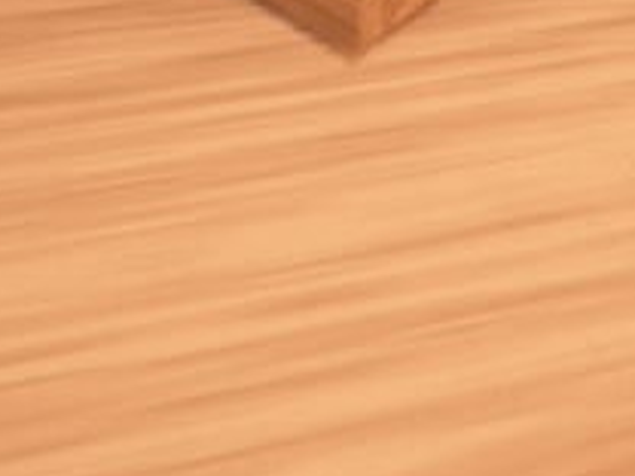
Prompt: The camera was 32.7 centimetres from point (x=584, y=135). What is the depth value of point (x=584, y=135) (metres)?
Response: 0.327 metres

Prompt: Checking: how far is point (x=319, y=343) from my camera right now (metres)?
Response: 0.273 metres

